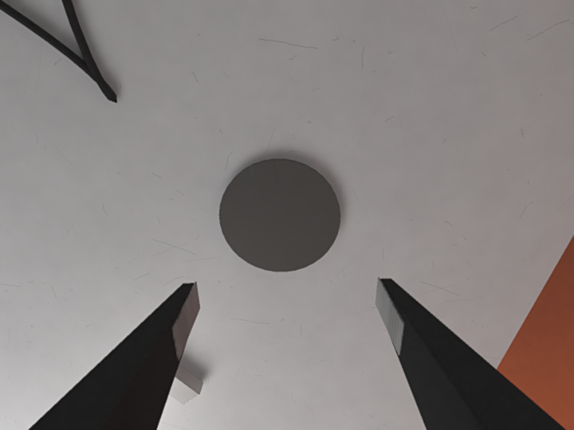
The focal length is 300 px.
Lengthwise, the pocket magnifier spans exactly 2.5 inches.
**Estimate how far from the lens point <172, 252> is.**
The depth of point <172, 252> is 10.6 inches.

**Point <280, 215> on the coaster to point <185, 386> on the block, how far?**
From point <280, 215> on the coaster to point <185, 386> on the block it is 8.4 inches.

